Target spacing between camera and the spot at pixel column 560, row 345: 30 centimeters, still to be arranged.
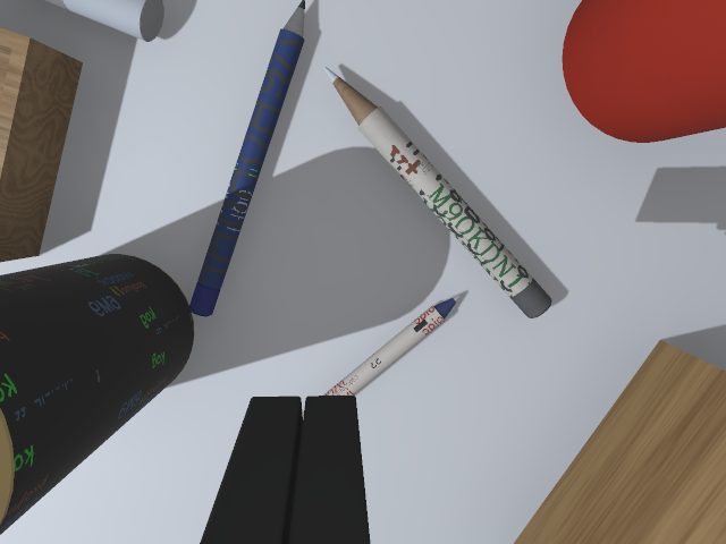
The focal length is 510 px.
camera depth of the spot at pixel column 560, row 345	23 centimeters
